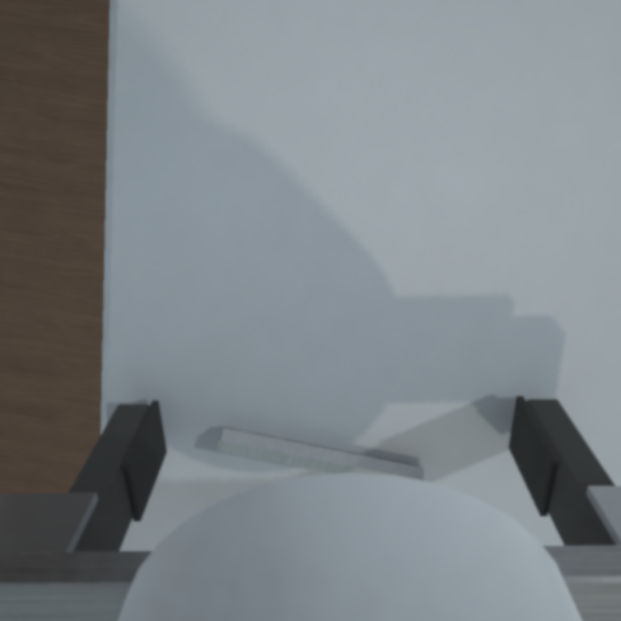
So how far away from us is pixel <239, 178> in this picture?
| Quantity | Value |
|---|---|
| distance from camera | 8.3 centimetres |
According to the information above, 8.3 centimetres.
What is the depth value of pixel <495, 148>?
Depth: 8.1 centimetres.
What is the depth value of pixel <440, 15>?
It's 7.3 centimetres away.
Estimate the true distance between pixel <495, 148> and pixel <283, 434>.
6.2 centimetres
